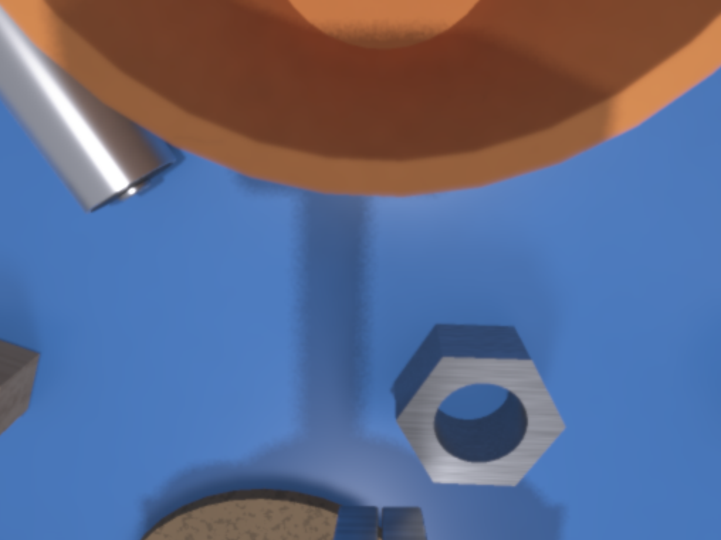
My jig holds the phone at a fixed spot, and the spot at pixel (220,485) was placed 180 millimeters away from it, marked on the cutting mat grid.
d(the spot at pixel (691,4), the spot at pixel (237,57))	54 millimeters
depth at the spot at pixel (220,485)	180 millimeters
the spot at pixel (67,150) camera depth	122 millimeters
